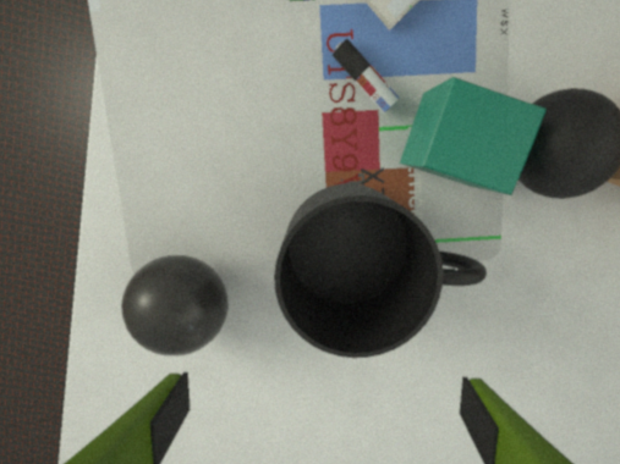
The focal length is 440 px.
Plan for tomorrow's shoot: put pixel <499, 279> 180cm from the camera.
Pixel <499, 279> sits 32.4cm from the camera.
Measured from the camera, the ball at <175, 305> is 26.3cm away.
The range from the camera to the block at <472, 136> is 23.9cm.
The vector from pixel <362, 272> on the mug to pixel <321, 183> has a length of 7.1cm.
